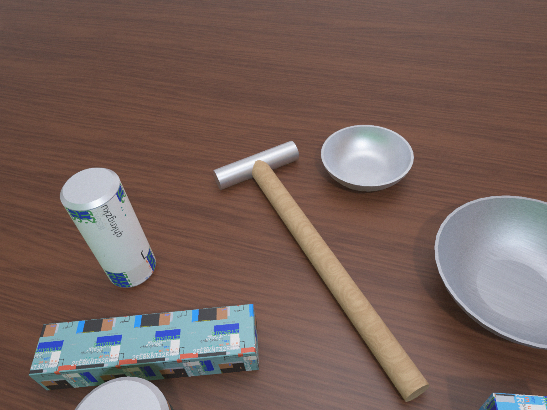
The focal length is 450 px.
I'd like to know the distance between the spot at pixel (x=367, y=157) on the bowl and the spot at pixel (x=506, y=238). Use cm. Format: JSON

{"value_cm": 19.4}

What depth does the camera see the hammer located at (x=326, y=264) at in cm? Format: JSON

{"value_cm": 46.2}

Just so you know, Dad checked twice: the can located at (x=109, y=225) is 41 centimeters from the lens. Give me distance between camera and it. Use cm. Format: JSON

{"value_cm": 41}

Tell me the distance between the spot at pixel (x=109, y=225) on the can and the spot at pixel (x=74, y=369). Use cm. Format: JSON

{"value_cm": 12.6}

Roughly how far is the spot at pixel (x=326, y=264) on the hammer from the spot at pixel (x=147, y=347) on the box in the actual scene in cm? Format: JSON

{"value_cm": 18.7}

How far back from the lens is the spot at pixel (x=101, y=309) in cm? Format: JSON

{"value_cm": 47.1}

